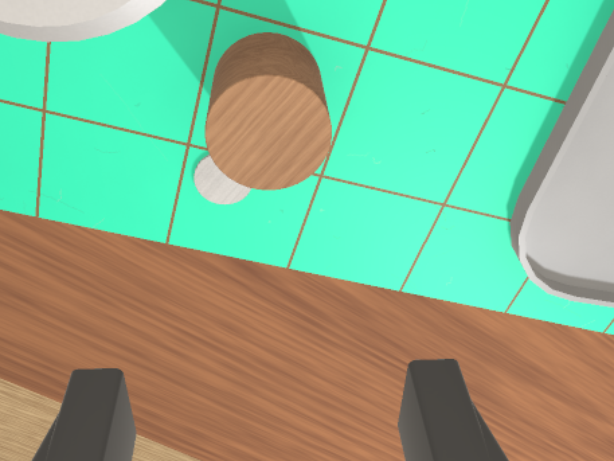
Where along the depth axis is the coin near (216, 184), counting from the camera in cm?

26.6 cm

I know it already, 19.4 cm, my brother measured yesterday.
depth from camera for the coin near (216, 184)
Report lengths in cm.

19.4 cm

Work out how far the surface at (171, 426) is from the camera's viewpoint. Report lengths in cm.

26.3 cm

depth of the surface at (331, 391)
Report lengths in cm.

25.5 cm

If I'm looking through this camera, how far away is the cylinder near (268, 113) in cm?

14.8 cm

